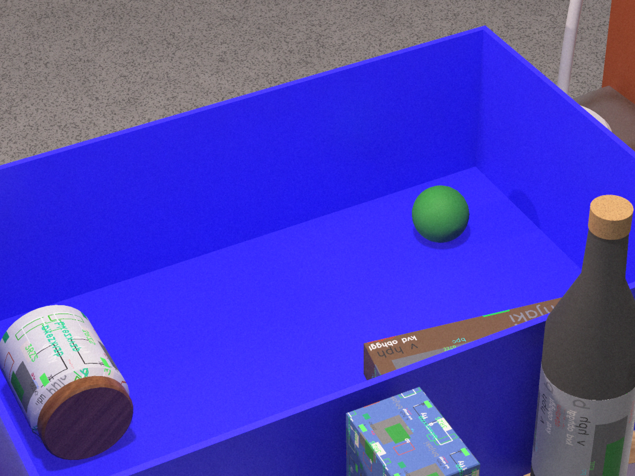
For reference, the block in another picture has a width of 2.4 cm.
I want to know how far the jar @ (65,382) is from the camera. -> about 126.5 cm
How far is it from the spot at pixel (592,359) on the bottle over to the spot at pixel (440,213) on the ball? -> about 39.6 cm
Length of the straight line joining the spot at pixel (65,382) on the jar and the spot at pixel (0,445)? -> about 11.4 cm
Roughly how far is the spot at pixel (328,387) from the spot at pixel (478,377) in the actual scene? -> about 21.9 cm
